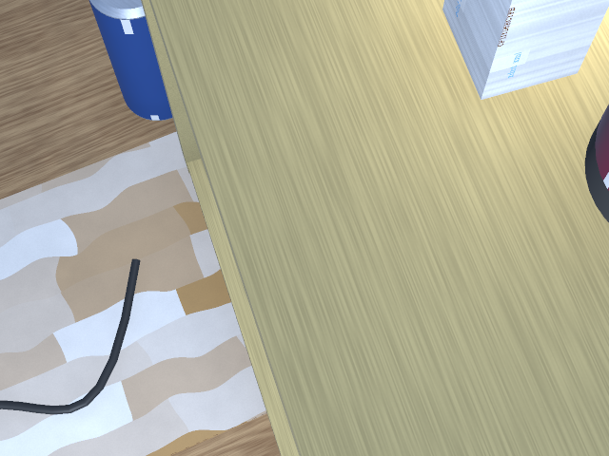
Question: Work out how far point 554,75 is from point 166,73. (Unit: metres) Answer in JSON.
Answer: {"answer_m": 0.261}

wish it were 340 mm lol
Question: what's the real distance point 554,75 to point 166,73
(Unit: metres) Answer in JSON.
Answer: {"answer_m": 0.261}

